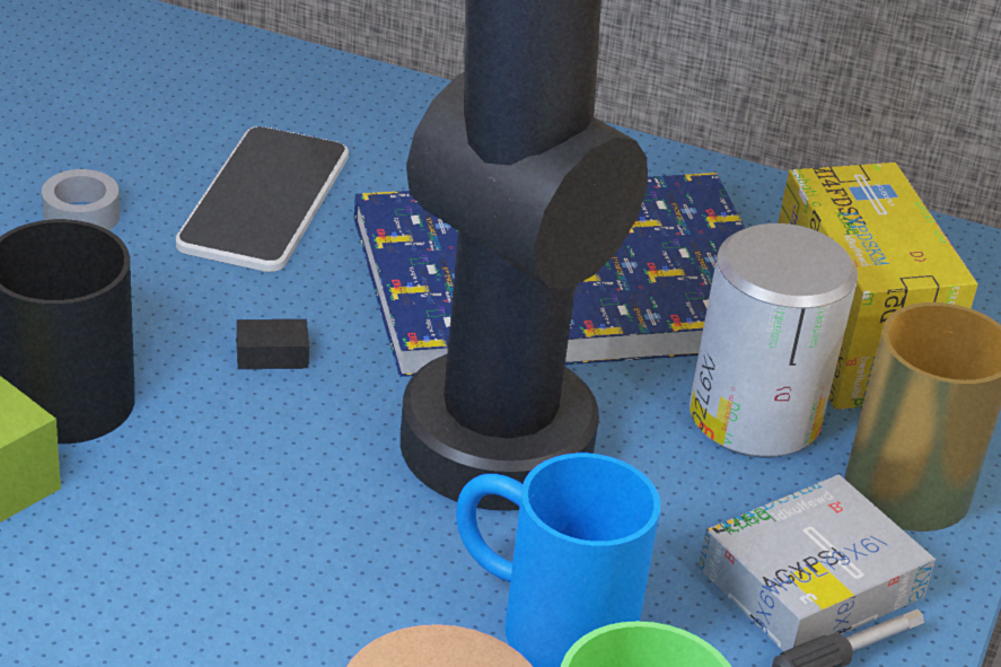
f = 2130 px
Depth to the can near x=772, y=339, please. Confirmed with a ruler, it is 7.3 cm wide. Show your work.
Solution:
Real size ≈ 7.3 cm (your figure)
Opposite edges: (704, 324), (838, 356)
Size in pixels = sqrt((838 - 704)^2 + (356 - 324)^2) = 138 px
Depth = focal length * real size / size in pixels = 2130 * 7.3 / 138 = 112.7 cm
